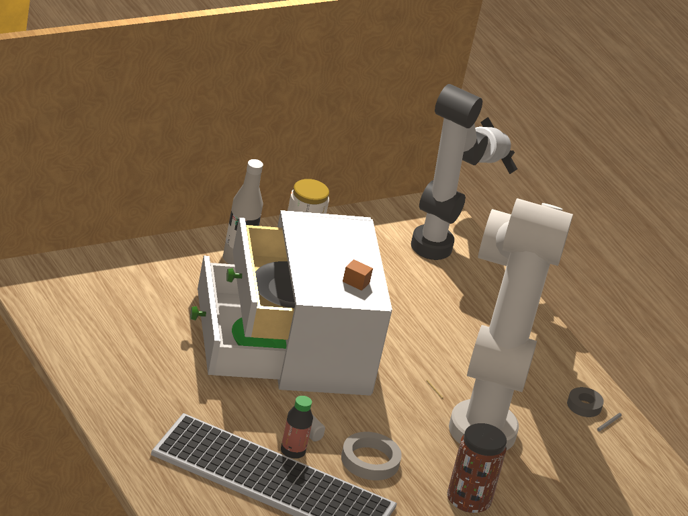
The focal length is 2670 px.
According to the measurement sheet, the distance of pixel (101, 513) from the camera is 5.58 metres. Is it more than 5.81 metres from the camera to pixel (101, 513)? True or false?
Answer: false
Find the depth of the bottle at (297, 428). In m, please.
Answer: The camera is 4.61 metres from the bottle at (297, 428).
